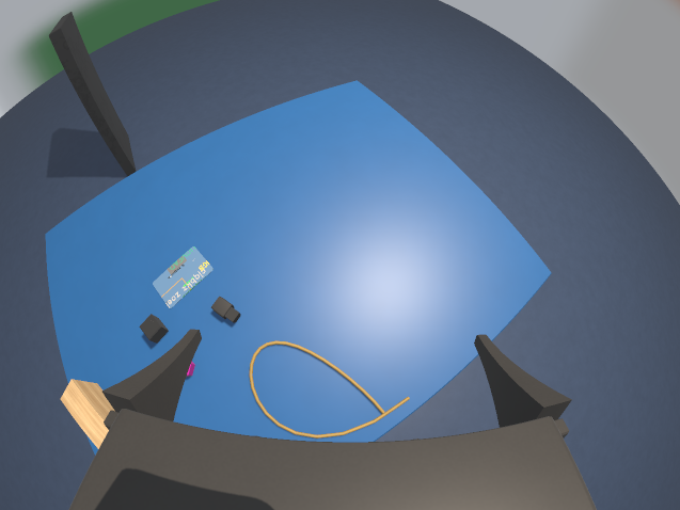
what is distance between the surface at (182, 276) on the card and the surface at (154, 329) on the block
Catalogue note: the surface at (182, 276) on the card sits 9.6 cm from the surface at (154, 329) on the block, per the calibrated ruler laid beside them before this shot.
9.6 cm.

